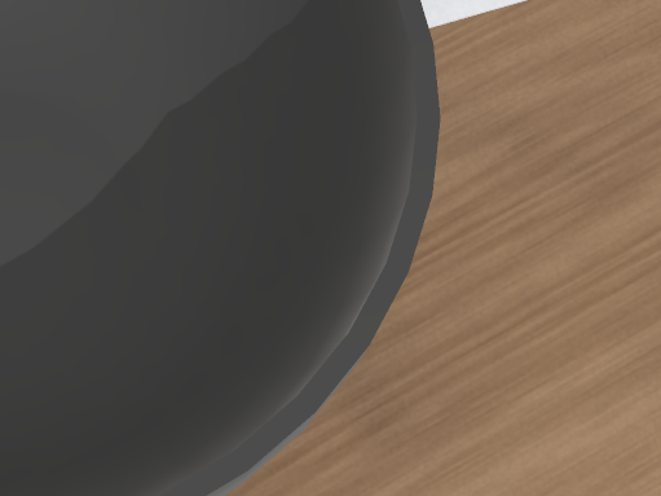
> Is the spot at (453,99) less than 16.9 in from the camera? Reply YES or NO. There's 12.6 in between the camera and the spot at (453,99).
YES
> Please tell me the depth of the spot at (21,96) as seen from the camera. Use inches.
12.2 in
